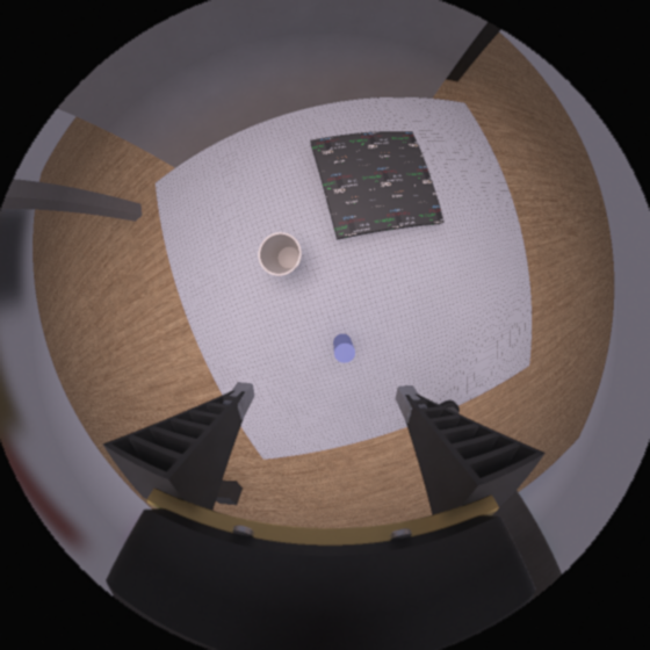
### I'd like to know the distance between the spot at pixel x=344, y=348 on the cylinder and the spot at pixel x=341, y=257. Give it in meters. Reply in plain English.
Straight-line distance, the spot at pixel x=344, y=348 on the cylinder to the spot at pixel x=341, y=257: 0.188 meters.

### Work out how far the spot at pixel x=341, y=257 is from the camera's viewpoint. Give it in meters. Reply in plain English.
Along the camera's viewing axis, the spot at pixel x=341, y=257 is 0.429 meters out.

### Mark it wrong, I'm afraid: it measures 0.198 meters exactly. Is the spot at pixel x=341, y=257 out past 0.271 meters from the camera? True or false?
false

